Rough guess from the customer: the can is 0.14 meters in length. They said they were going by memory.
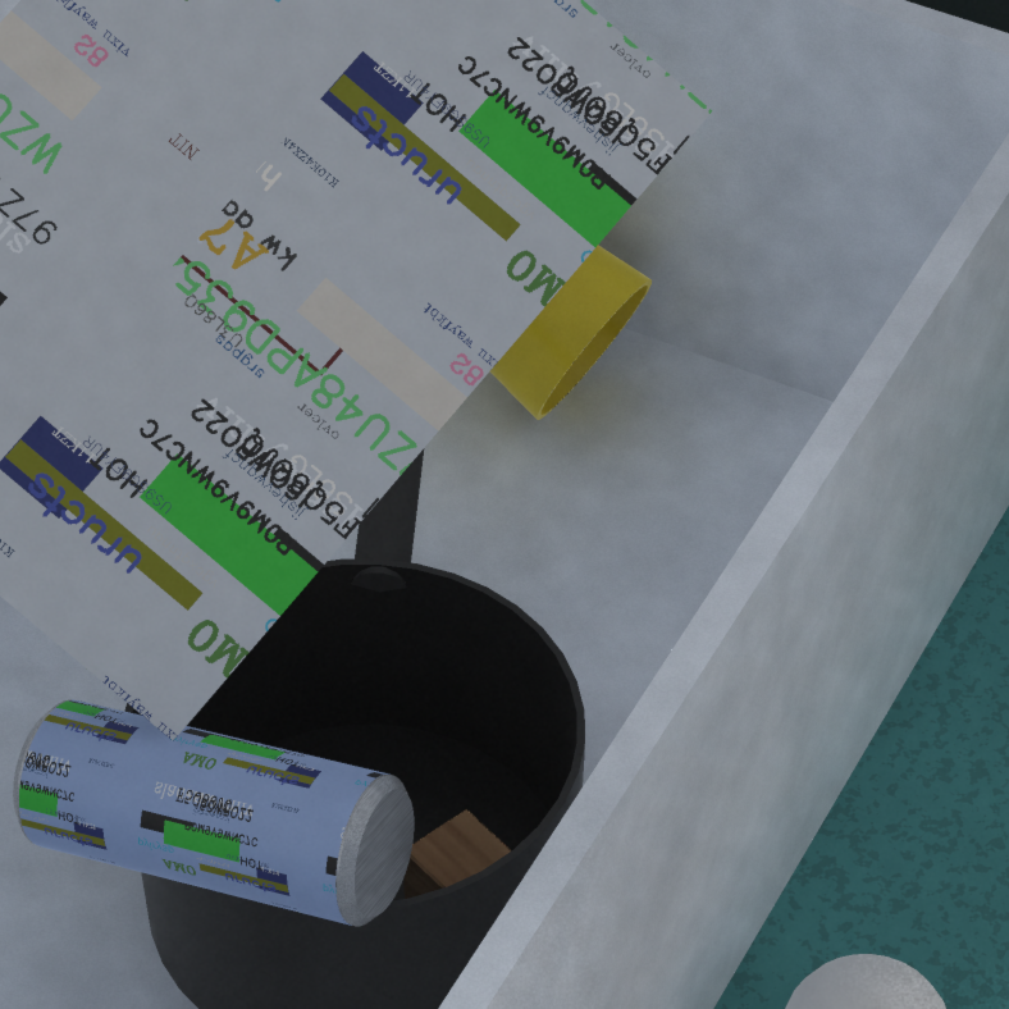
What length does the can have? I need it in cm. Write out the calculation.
Distance from the camera ≈ 128.2 cm
Edge pixels: (18, 761), (408, 859)
Apparent size = √((408 − 18)² + (859 − 761)²) = 402 px
Focal length ≈ 3700 px
Actual size = distance from the camera × apparent size / focal length = 128.2 × 402 / 3700 = 13.9 cm
